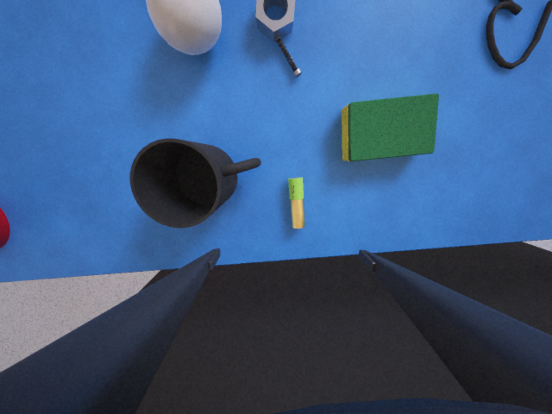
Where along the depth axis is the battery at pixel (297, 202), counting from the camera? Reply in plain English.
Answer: About 25.4 cm from the camera.
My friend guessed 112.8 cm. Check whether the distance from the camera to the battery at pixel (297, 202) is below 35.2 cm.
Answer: yes
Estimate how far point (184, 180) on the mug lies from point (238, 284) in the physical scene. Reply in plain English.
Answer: Approximately 51.3 cm.
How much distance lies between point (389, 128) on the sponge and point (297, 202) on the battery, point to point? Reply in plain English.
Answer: Around 13.1 cm, point to point.
